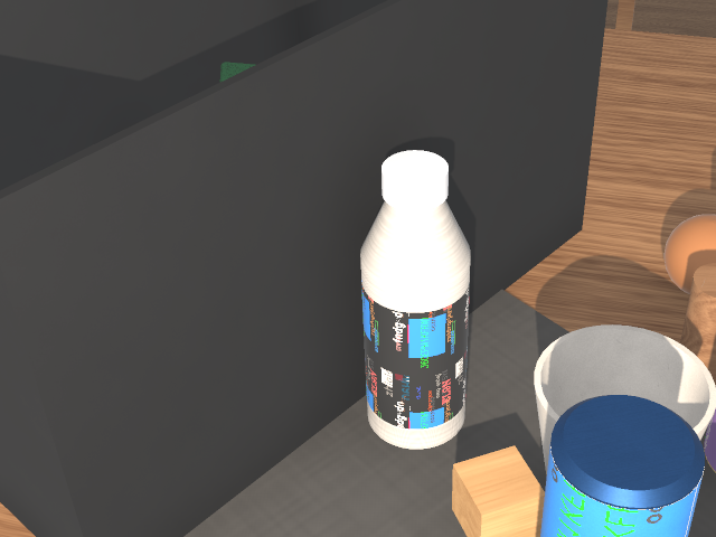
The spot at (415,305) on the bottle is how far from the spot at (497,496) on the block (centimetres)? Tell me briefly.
Around 9.4 centimetres, point to point.
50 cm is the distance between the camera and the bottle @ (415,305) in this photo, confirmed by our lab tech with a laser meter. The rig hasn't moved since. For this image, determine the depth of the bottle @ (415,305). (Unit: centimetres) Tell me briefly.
Based on your figure, 50 centimetres.
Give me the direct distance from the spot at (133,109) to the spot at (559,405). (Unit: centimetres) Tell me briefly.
I get 36.3 centimetres.
